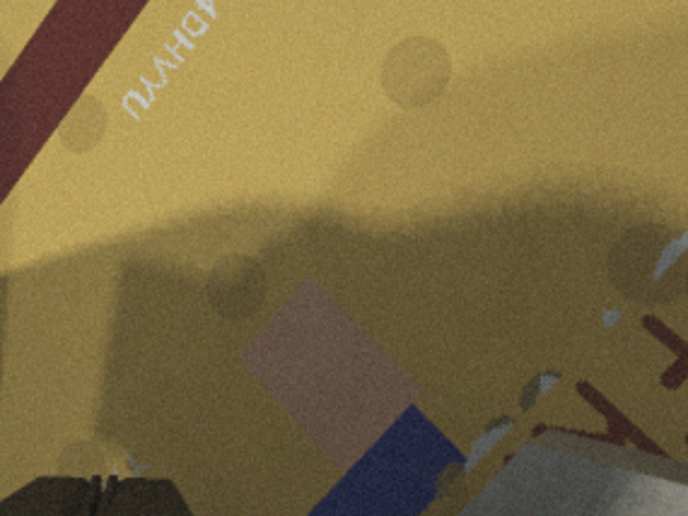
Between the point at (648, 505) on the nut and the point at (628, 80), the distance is 1.5 inches.
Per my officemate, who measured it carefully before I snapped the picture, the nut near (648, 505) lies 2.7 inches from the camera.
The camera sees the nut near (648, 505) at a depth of 2.7 inches.
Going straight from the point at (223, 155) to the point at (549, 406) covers 1.8 inches.
